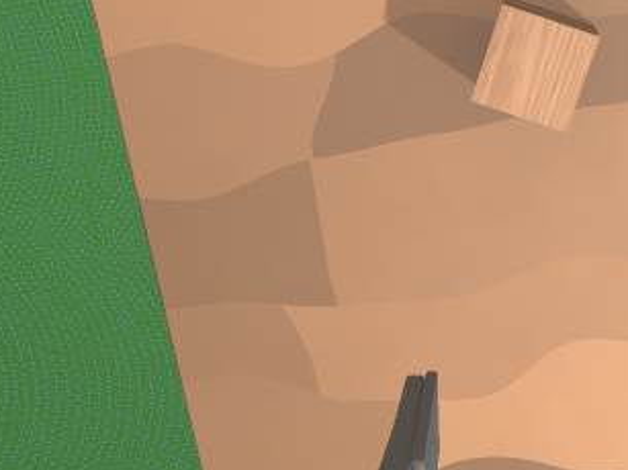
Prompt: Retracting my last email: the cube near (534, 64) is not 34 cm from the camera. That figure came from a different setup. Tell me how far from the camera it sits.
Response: 37.2 cm

